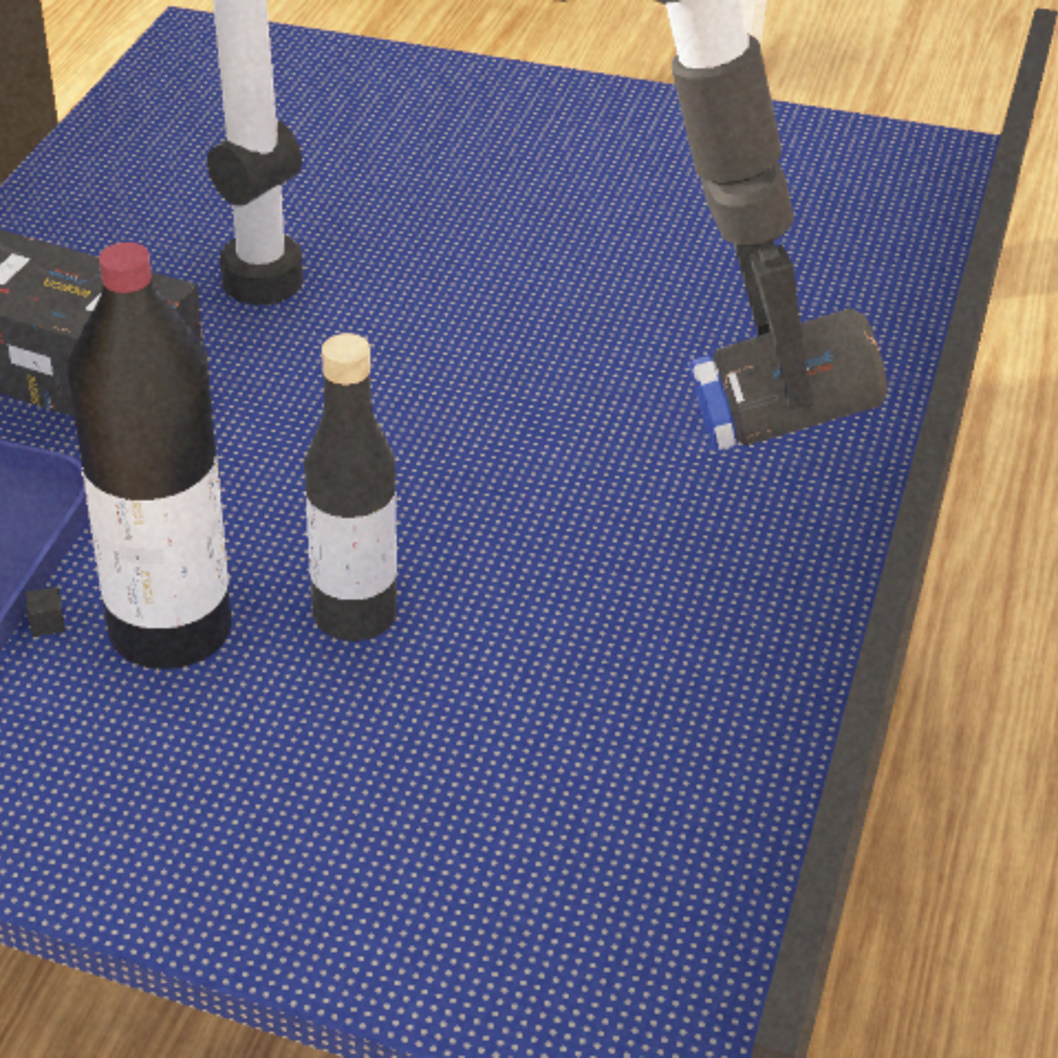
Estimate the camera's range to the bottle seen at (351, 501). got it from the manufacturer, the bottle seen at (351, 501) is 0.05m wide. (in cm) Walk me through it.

True span = 5.0 cm (your figure)
Endpoints: (307, 490), (393, 486)
Apparent span = √((393 - 307)² + (490 - 486)²) = 86 px
Focal length ≈ 1950 px
Depth = focal length × true span / apparent span = 1950 × 5.0 / 86 = 113.4 cm
